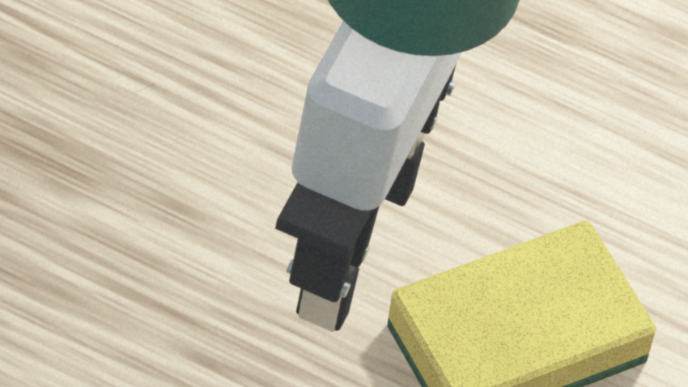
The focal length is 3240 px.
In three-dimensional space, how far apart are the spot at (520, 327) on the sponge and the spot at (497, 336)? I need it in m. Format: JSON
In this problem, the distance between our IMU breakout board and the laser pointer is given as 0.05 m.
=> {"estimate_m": 0.01}
